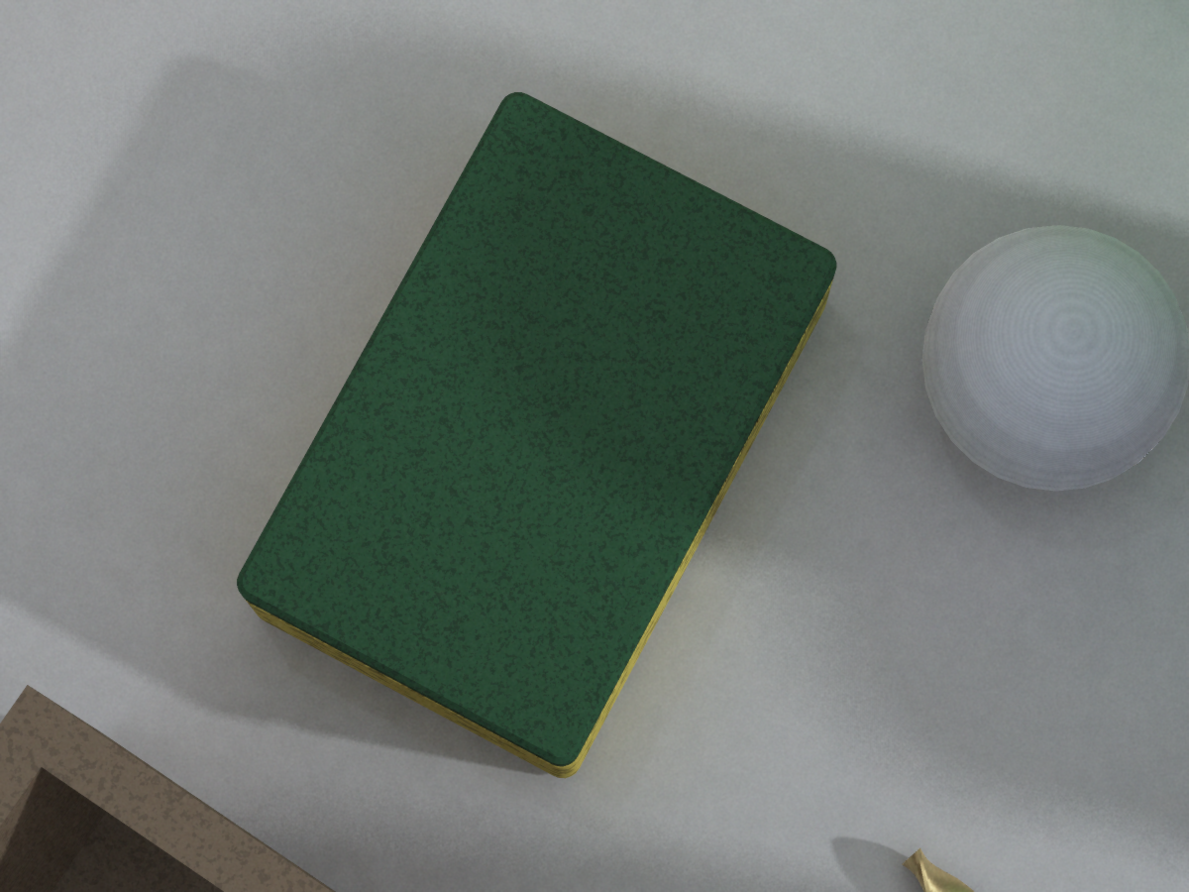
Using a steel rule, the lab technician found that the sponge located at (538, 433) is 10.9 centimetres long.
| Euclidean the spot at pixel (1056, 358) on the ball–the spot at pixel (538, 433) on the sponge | 9.5 centimetres |
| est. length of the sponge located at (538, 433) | 10.9 centimetres |
